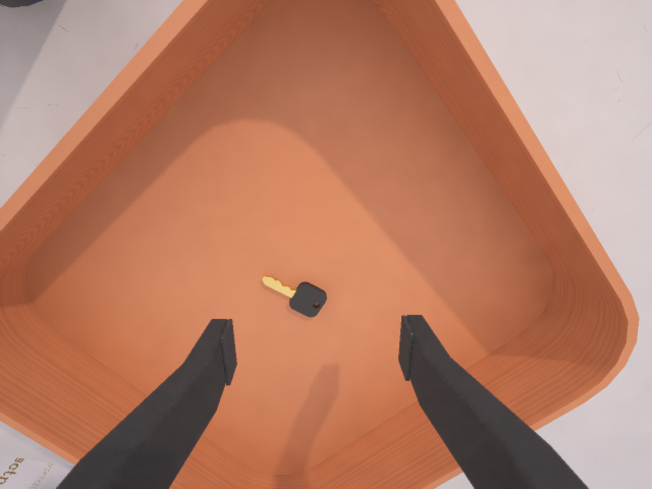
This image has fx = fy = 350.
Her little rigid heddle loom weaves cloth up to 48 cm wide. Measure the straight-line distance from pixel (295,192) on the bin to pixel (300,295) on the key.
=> 5.9 cm.
